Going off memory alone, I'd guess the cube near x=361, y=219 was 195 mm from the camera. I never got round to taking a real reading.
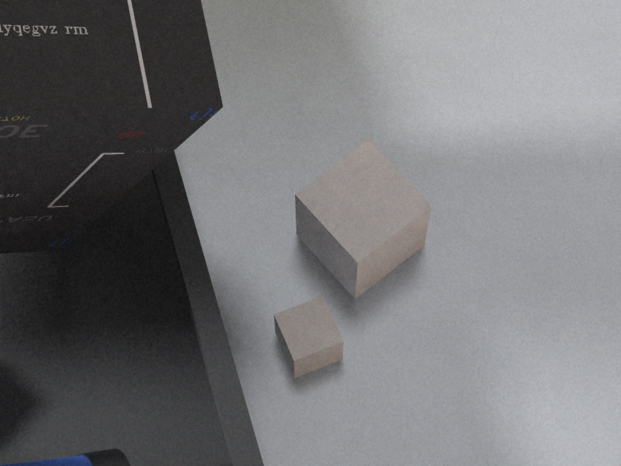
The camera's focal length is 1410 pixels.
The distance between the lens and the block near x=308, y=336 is 682 mm.
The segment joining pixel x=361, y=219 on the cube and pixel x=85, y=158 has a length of 150 mm.
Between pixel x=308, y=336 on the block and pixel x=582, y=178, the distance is 176 mm.
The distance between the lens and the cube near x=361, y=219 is 684 mm.
